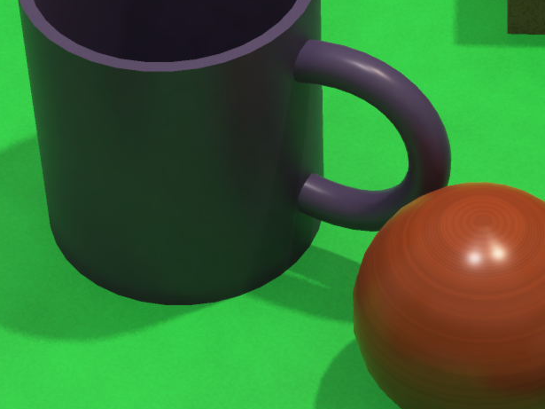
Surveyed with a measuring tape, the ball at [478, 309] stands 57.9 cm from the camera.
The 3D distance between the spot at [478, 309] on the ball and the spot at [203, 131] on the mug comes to 8.9 cm.
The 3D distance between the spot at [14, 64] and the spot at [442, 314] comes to 20.7 cm.
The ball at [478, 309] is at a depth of 57.9 cm.
